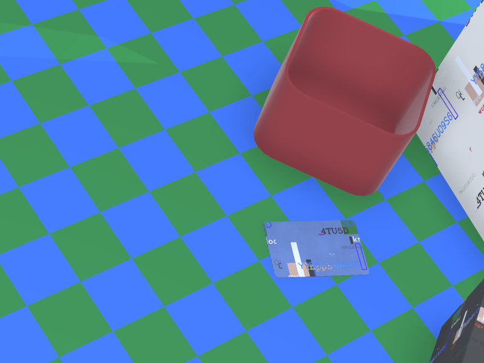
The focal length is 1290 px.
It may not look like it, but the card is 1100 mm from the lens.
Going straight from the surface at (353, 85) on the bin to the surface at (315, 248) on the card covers 184 mm.
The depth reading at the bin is 1202 mm.
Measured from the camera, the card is 1100 mm away.
